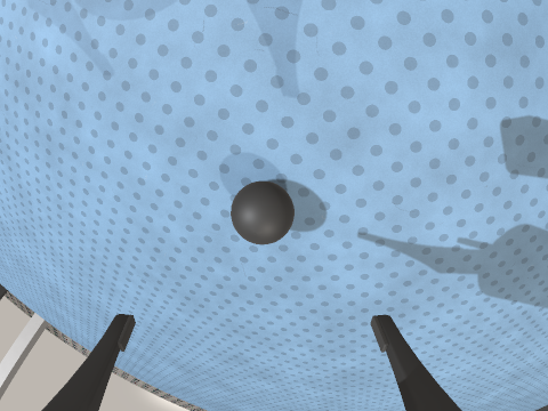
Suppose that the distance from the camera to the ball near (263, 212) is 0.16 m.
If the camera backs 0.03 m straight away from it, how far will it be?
0.19 m

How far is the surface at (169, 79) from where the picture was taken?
0.157 m

